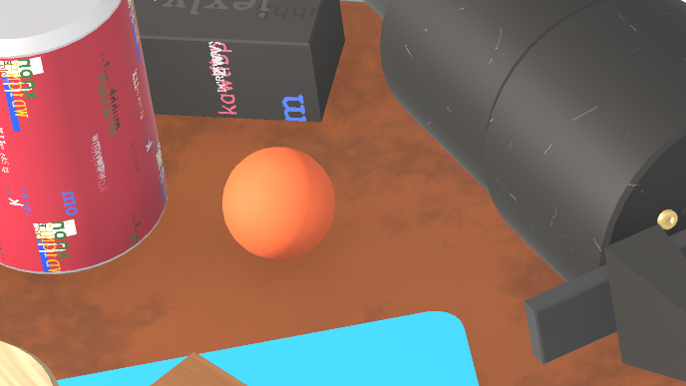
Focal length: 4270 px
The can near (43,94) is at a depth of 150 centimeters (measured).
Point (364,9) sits 165.6 centimeters from the camera.
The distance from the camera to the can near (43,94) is 150 centimeters.
